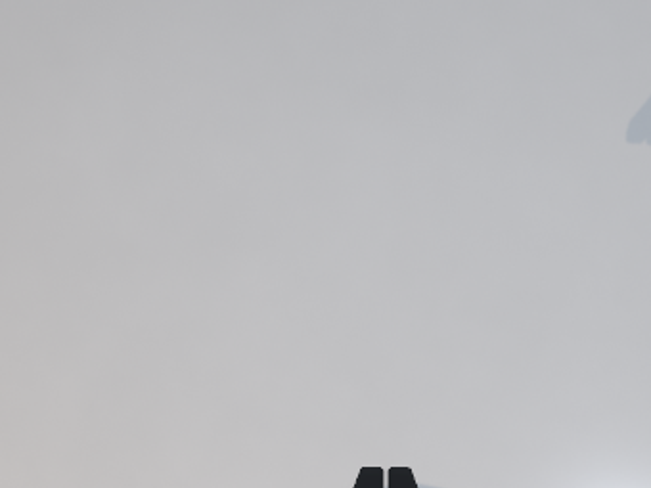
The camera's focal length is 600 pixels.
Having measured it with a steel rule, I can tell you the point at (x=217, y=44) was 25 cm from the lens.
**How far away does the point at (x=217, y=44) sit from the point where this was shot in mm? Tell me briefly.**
250 millimeters from the camera.

